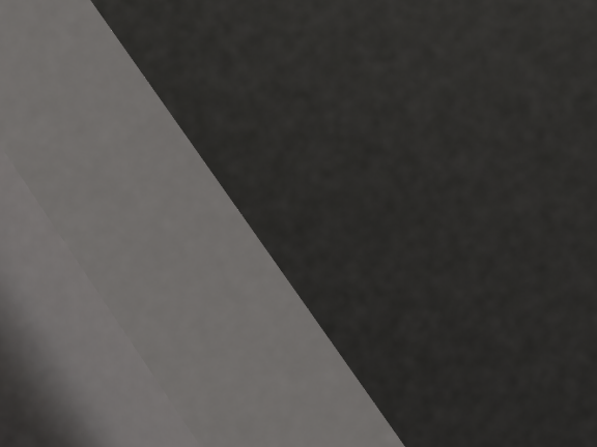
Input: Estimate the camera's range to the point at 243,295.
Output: It's about 43.9 centimetres away.
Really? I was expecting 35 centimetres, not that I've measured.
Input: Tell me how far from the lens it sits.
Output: Estimated at 43.9 centimetres.
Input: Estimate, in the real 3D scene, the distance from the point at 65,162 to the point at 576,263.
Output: Estimated: 14.6 centimetres.
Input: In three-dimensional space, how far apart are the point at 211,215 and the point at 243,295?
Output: roughly 1 centimetre
